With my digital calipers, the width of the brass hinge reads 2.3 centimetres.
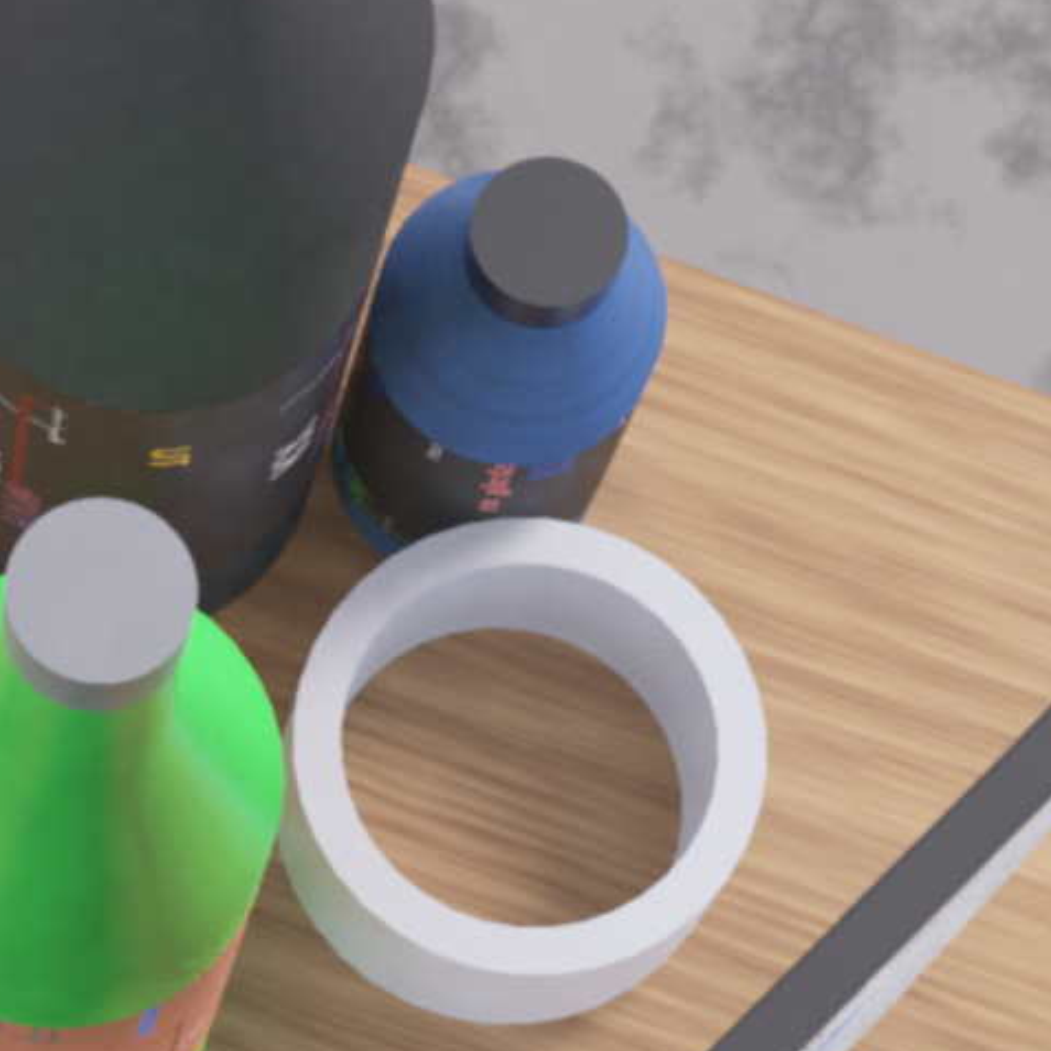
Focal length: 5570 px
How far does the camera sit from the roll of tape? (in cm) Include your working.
Physical size: about 9.4 cm
Edges: (299, 692), (742, 853)
Apparent size = sqrt((742 - 299)^2 + (853 - 692)^2) = 471 px
Distance from the camera = focal length * physical size / apparent size = 5570 * 9.4 / 471 = 111.2 cm
